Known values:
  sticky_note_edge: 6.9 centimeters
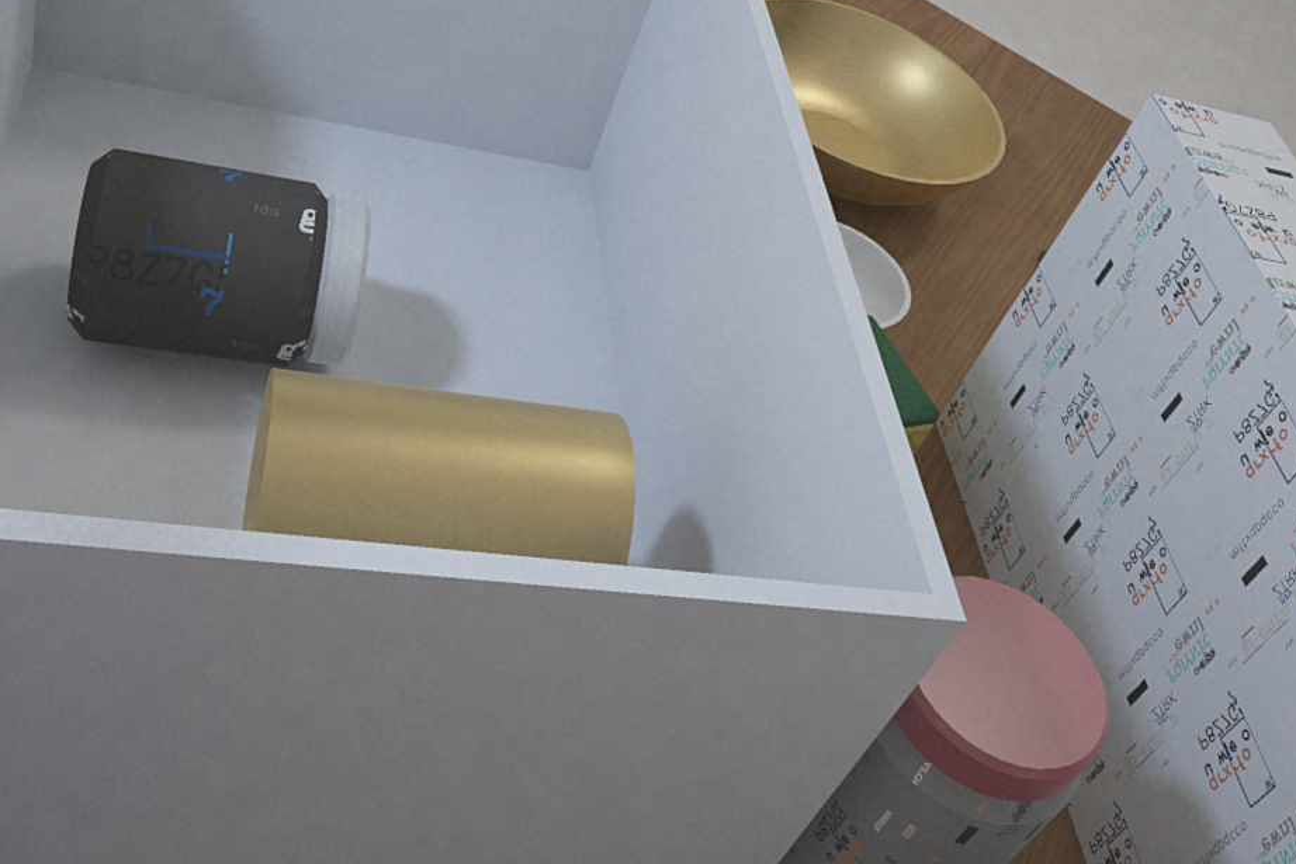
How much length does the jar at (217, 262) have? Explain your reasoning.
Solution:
Distance from the camera ≈ 48.6 cm
Edges: (74, 240), (363, 288)
Apparent size = √((363 - 74)² + (288 - 240)²) = 293 px
Focal length ≈ 1430 px
Physical size = distance from the camera · apparent size / focal length = 48.6 · 293 / 1430 = 10.0 cm
